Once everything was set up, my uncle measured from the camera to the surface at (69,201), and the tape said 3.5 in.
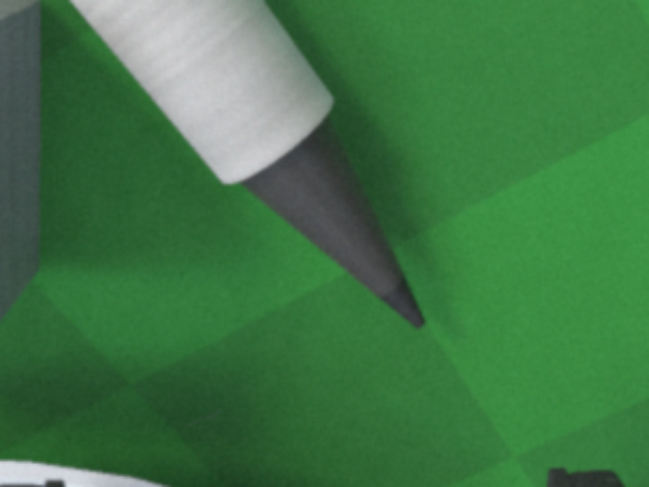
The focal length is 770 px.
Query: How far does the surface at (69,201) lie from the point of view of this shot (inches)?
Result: 3.5 in
